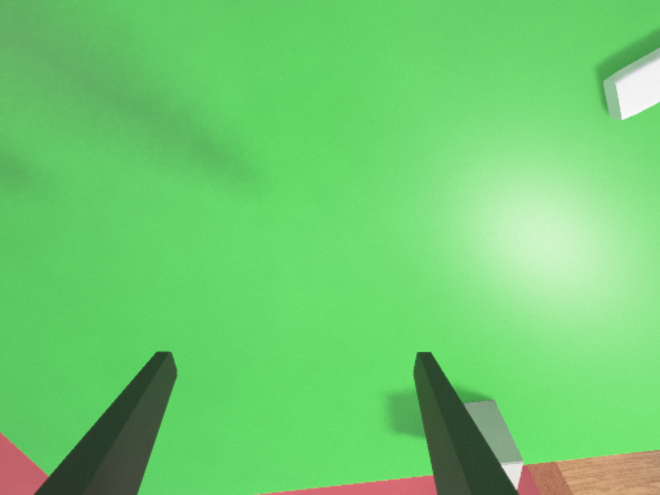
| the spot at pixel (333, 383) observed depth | 25.4 centimeters. |
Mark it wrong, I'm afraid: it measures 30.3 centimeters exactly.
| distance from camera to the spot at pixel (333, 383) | 30.3 centimeters. |
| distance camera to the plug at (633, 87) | 17.8 centimeters. |
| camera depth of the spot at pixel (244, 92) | 18.4 centimeters. |
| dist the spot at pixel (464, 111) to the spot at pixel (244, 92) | 11.6 centimeters. |
